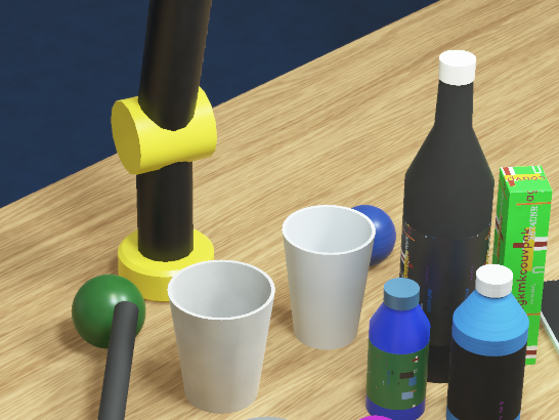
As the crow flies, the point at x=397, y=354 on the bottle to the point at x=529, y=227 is 0.16 meters.
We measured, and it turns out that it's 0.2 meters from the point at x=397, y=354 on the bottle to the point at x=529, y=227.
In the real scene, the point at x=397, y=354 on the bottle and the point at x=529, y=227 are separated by 0.2 meters, point to point.
